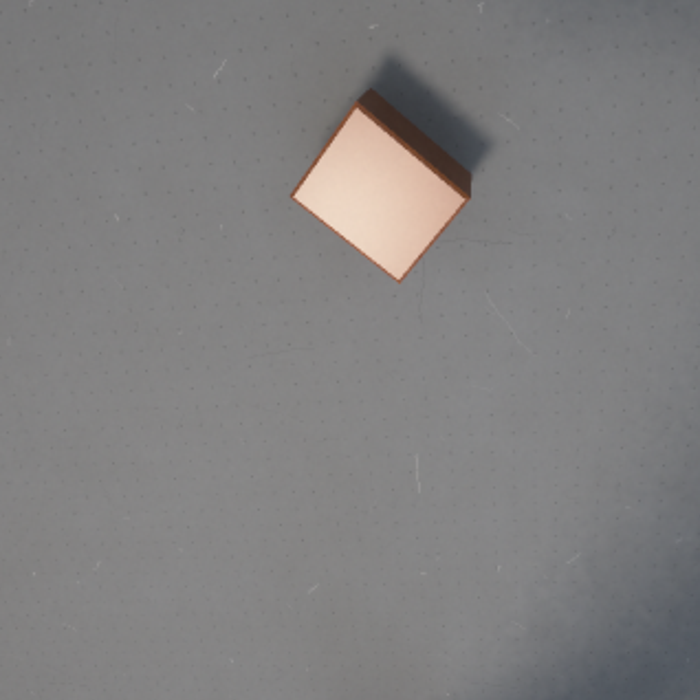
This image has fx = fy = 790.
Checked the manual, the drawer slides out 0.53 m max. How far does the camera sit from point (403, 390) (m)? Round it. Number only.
0.37

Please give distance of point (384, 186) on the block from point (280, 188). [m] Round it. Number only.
0.07

